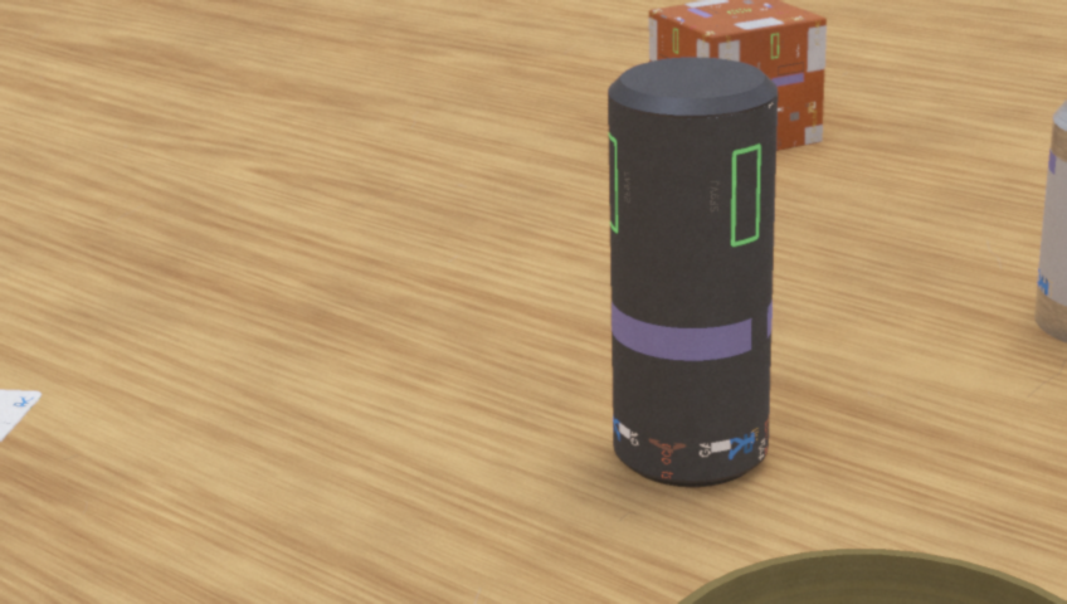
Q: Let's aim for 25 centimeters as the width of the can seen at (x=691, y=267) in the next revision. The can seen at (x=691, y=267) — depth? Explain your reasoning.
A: Actual size ≈ 5.2 cm
Endpoints: (610, 271), (773, 271)
Size in pixels = 773 - 610 = 163 px
Focal length ≈ 1710 px
Distance = focal length × actual size / size in pixels = 1710 × 5.2 / 163 = 54.6 cm
